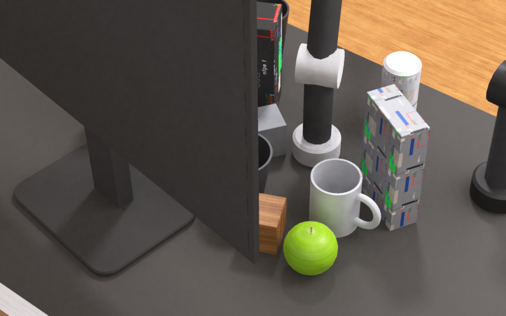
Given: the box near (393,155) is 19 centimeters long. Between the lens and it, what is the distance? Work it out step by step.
Physical size = 19.0 cm (given)
Endpoints: (388, 228), (399, 90)
Size in pixels = sqrt((399 - 388)**2 + (228 - 90)**2) = 138 px
Focal length ~ 1040 px
Depth = focal length * physical size / size in pixels = 1040 * 19.0 / 138 = 143.2 cm
